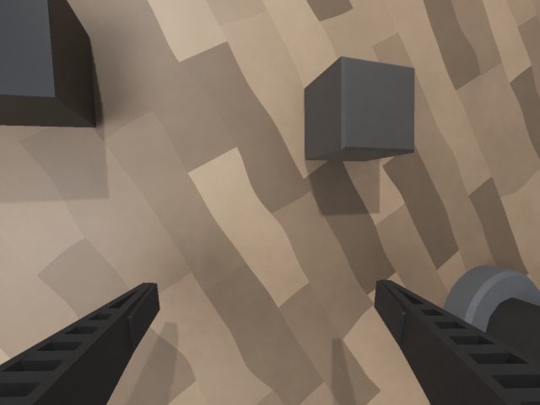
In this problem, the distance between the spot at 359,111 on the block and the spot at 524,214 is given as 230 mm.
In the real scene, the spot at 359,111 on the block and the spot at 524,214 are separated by 230 mm, point to point.
